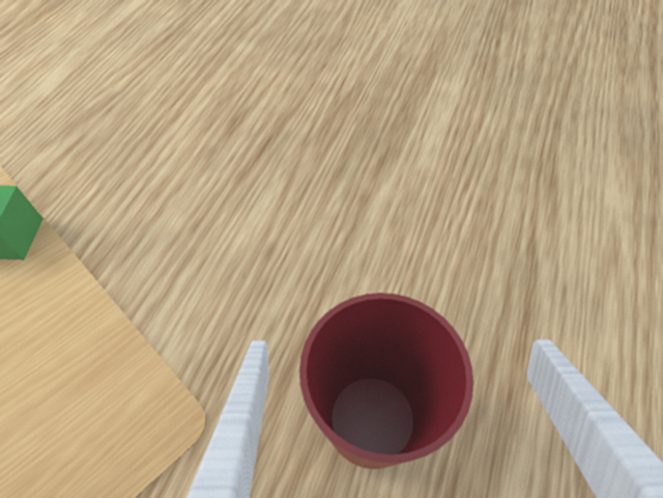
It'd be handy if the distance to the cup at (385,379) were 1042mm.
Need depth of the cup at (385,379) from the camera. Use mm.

Roughly 279mm

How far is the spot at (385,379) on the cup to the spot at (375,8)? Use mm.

Roughly 395mm

